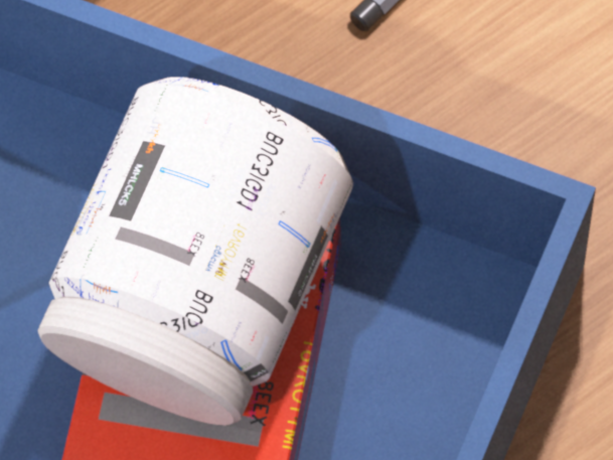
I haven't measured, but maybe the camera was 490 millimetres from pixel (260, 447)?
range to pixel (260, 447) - 1190 millimetres
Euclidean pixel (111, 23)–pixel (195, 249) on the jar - 136 millimetres
